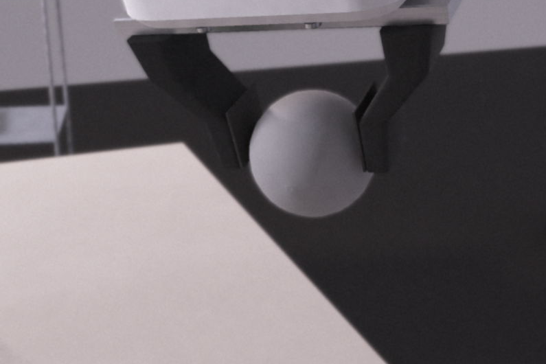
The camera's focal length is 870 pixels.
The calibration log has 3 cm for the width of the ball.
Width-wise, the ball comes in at 3 cm.
